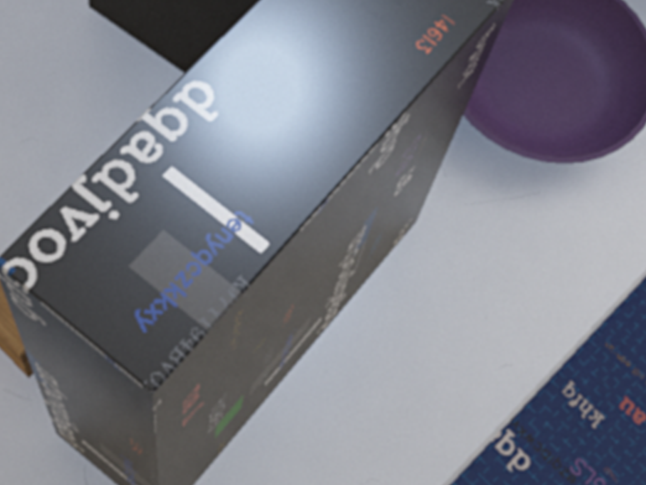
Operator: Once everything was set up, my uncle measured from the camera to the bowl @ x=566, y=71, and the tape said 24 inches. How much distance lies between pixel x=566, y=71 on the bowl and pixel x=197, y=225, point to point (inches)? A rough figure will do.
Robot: roughly 12 inches
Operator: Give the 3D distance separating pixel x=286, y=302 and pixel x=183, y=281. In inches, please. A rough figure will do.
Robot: roughly 3 inches
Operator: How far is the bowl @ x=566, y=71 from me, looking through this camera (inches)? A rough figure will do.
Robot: 24 inches
